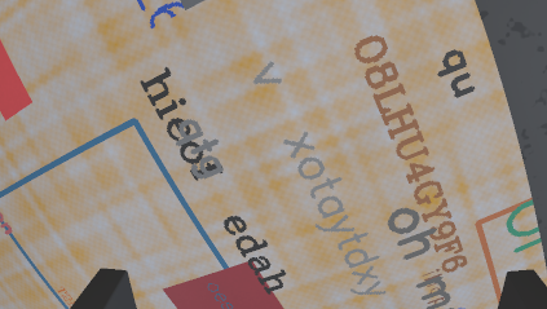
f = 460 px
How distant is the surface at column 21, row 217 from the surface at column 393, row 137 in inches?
4.7 inches.
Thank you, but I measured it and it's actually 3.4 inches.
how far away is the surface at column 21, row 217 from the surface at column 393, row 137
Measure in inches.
3.4 inches.
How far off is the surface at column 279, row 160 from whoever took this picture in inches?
3.4 inches.
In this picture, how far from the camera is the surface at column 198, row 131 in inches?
3.3 inches.
